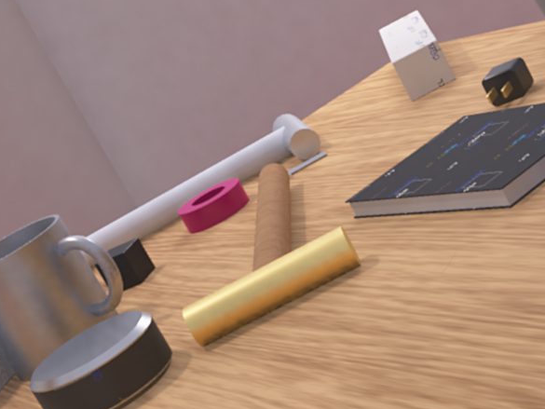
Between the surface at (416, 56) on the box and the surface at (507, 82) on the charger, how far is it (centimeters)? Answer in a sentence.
The distance from the surface at (507, 82) on the charger to the surface at (416, 56) on the box is 18 cm.
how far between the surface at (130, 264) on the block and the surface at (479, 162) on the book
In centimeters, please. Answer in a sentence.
The Euclidean distance from the surface at (130, 264) on the block to the surface at (479, 162) on the book measures 33.6 cm.
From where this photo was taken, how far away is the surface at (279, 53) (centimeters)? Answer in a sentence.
The camera depth at the surface at (279, 53) is 471.6 cm.
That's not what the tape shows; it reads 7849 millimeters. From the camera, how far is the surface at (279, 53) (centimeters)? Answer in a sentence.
The surface at (279, 53) is at a depth of 784.9 cm.
